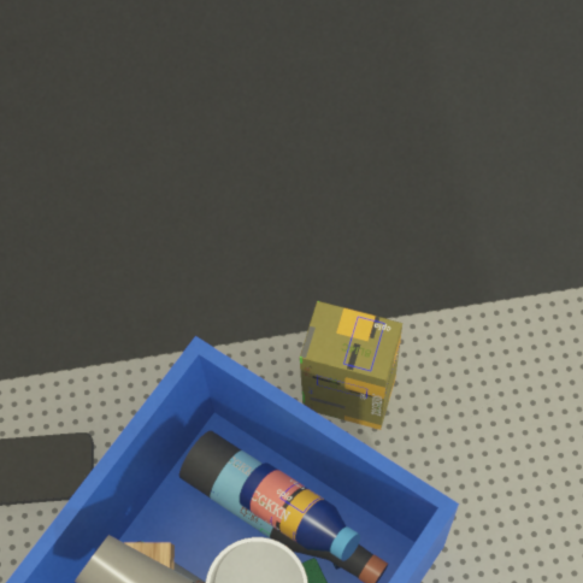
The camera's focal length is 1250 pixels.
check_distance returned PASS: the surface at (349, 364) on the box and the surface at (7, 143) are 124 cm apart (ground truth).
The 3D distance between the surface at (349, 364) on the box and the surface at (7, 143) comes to 124 cm.
